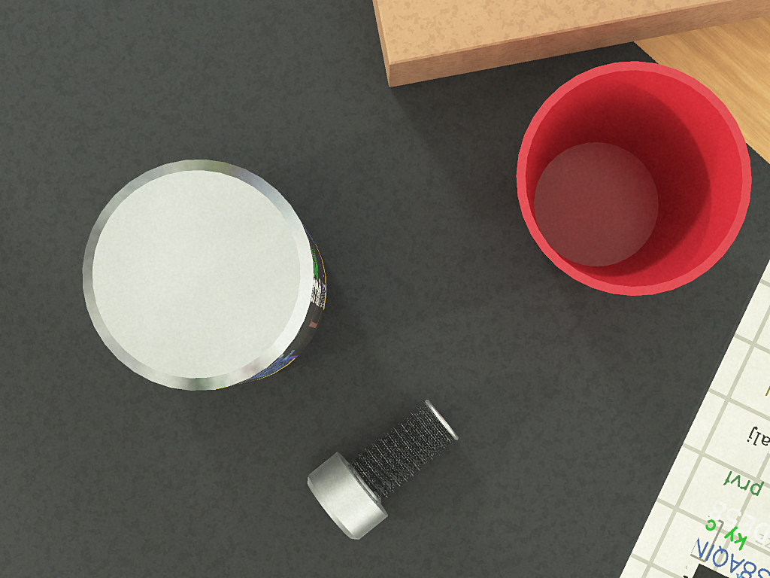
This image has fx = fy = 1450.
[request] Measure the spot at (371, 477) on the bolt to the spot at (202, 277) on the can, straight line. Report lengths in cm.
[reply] About 12.5 centimetres.
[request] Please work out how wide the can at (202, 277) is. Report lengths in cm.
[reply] About 7.3 centimetres.
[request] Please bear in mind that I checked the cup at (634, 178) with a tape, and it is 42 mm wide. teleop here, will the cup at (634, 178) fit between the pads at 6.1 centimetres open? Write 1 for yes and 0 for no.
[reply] 1
